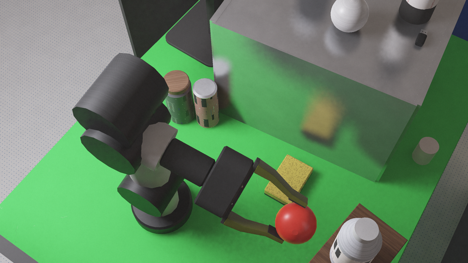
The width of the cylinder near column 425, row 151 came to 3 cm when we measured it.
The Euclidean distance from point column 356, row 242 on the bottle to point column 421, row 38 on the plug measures 33 cm.
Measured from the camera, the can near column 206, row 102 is 81 cm away.
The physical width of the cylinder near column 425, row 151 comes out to 3 cm.
